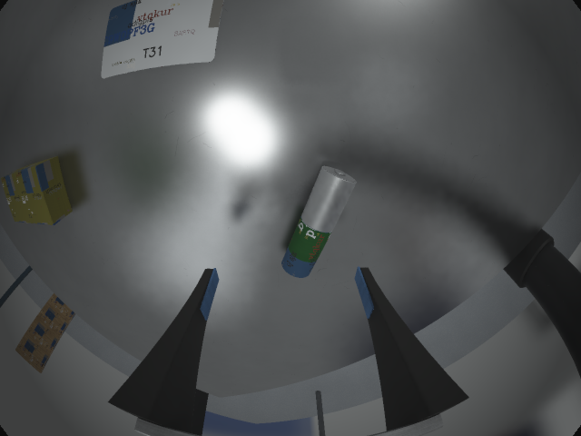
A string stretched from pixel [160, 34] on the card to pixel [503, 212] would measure 12.2 inches.
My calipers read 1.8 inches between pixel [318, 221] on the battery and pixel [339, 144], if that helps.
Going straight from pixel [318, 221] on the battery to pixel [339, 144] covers 1.8 inches.
